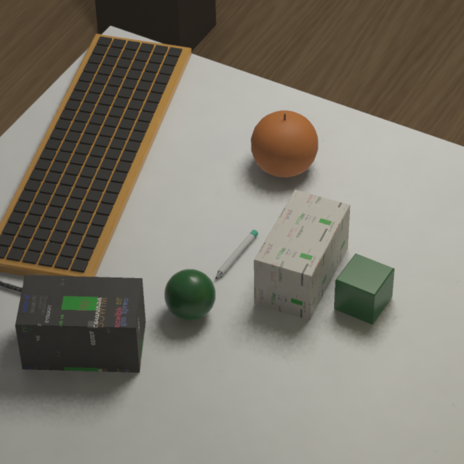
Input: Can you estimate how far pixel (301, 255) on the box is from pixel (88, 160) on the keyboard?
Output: 0.34 m
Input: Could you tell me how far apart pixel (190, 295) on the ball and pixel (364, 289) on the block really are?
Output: 0.19 m
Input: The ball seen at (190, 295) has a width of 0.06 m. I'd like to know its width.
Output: 0.06 m
